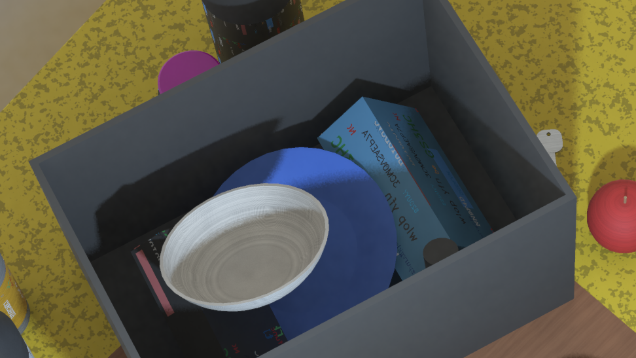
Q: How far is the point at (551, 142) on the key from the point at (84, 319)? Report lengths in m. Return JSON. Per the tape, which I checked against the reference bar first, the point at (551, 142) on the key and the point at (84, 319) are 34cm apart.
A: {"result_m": 0.34}
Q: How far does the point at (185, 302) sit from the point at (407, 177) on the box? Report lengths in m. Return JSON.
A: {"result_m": 0.17}
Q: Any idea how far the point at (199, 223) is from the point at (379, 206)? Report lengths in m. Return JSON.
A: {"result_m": 0.12}
